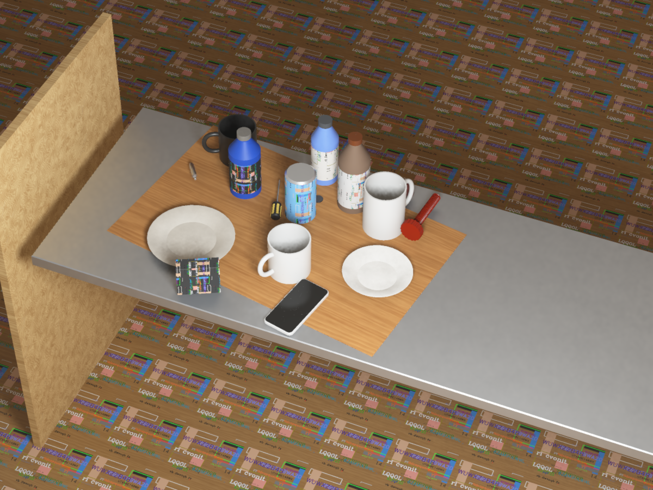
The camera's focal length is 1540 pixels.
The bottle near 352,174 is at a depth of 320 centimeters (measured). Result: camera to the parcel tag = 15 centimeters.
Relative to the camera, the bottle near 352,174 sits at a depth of 320 centimeters.
